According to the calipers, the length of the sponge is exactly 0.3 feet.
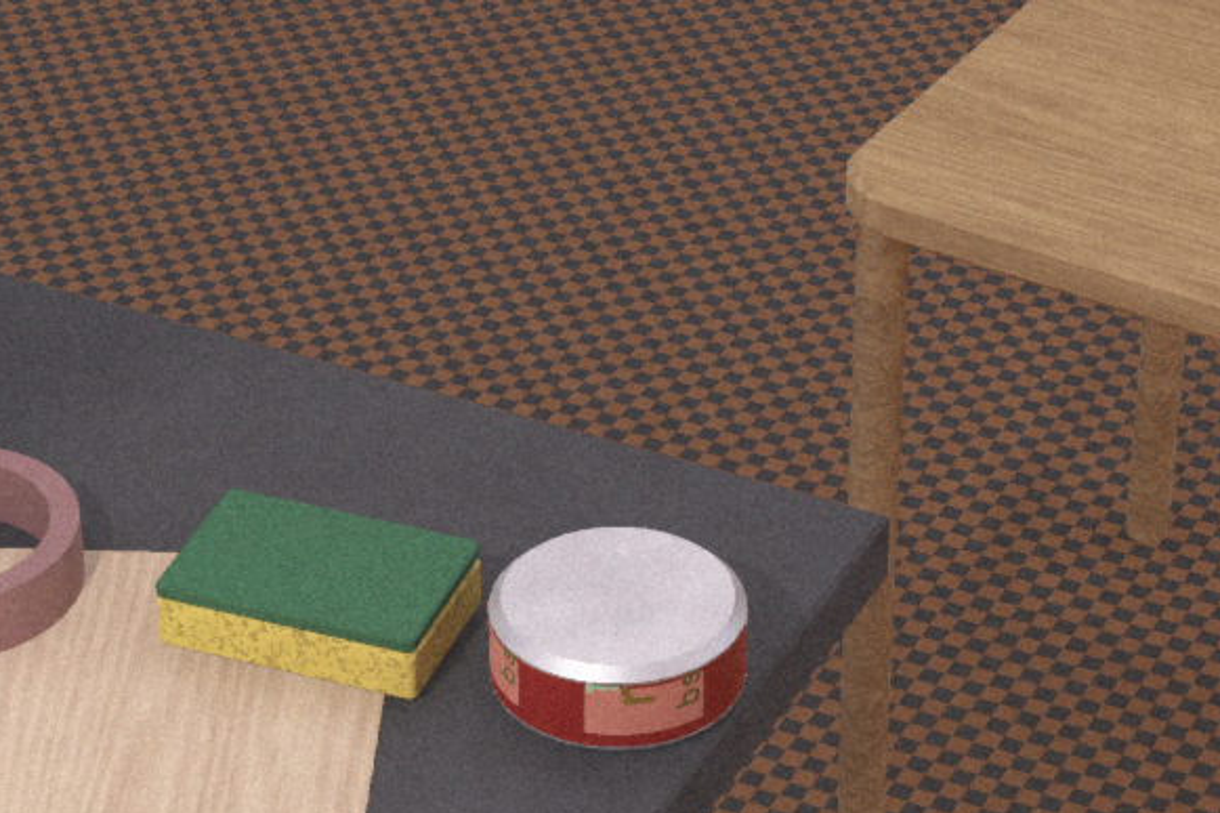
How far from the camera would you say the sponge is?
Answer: Around 4.1 feet
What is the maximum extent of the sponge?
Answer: 0.3 feet
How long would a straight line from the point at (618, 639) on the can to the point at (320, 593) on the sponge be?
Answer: Around 0.3 feet
